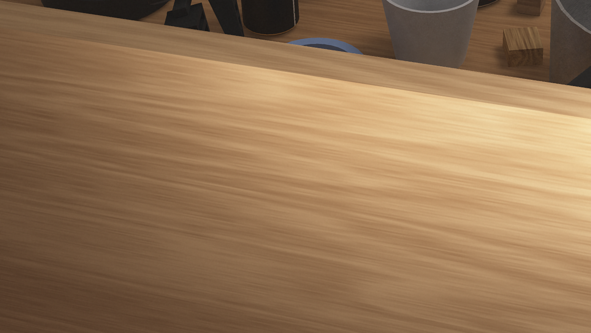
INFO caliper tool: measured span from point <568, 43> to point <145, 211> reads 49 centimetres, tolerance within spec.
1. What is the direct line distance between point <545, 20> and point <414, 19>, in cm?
14 centimetres
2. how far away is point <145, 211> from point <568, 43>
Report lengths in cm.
I'll go with the given 49 centimetres.
